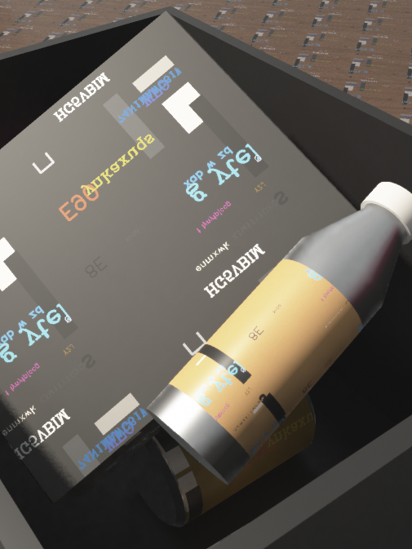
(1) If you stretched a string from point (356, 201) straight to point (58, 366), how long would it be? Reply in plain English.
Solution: It comes to 8.5 inches.
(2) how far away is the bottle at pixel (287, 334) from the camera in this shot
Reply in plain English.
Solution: It's roughly 13.2 inches from the lens.
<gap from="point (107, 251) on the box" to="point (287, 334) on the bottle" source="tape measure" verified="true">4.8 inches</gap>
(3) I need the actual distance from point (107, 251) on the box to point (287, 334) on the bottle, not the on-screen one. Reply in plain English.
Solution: 4.8 inches
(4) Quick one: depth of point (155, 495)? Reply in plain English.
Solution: The depth is 18.5 inches.
